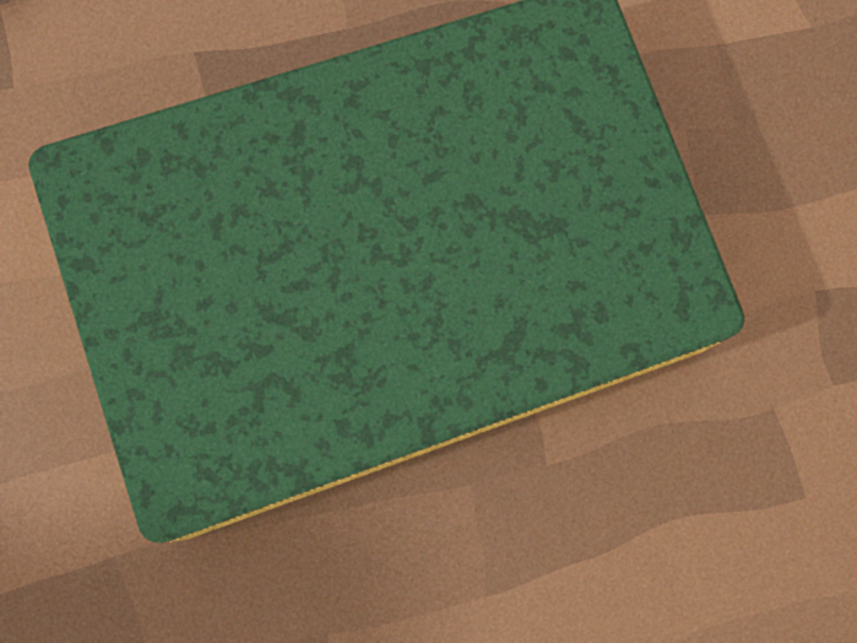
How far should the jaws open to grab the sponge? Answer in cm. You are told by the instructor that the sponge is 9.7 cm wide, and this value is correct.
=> 9.7 cm.
